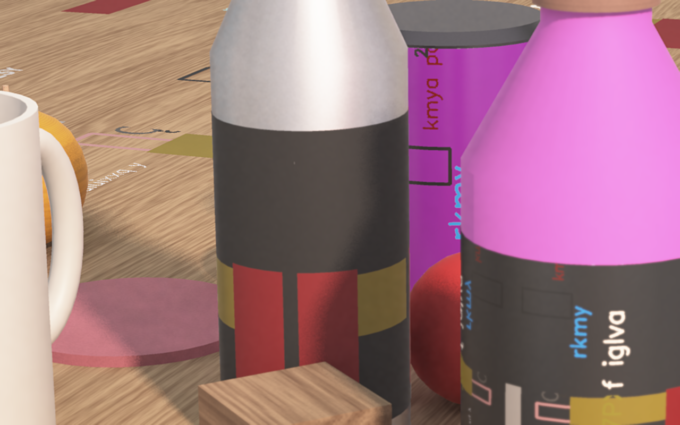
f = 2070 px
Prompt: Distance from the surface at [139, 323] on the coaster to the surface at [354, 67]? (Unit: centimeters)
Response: 19.6 cm

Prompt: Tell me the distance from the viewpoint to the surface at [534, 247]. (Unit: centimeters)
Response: 47.2 cm

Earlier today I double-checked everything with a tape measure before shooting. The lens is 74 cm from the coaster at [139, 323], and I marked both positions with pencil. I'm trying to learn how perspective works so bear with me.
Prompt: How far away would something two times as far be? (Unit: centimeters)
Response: 148 cm

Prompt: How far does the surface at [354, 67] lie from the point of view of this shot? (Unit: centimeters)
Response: 57.8 cm

